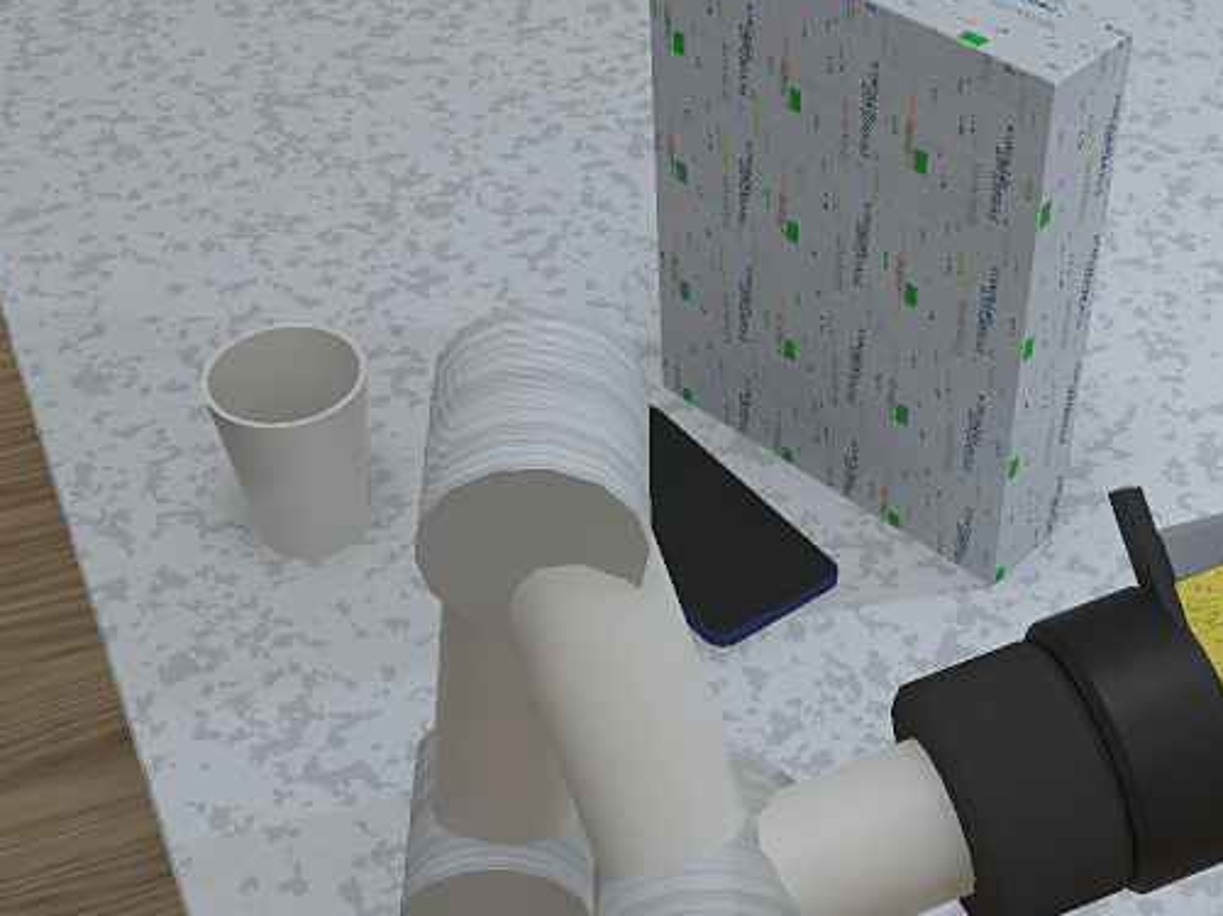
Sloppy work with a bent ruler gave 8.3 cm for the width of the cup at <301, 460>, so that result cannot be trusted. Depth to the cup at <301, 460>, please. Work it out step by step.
Actual span ≈ 6.5 cm
Edge pixels: (222, 443), (366, 438)
Apparent span = √((366 - 222)² + (443 - 438)²) = 144 px
Focal length ≈ 2030 px
Distance = focal length × actual span / apparent span = 2030 × 6.5 / 144 = 91.6 cm
